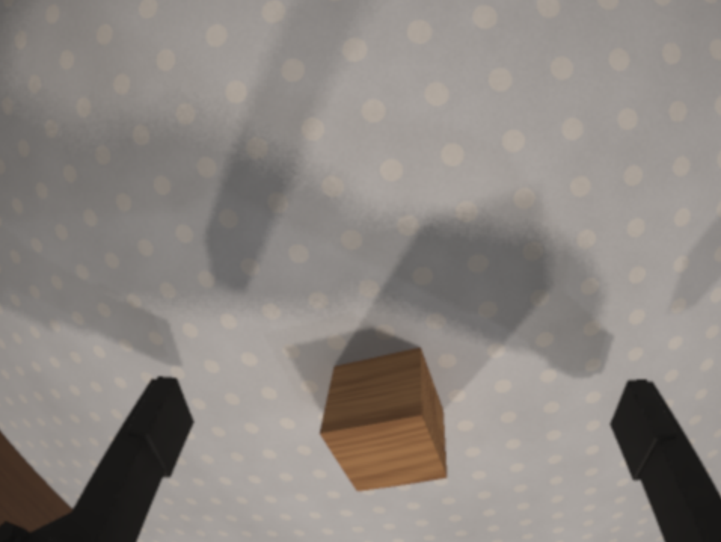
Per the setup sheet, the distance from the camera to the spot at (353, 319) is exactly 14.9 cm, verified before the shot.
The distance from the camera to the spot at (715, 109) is 10.1 cm.
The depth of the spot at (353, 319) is 14.9 cm.
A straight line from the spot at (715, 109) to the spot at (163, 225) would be 17.6 cm long.
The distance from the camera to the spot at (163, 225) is 14 cm.
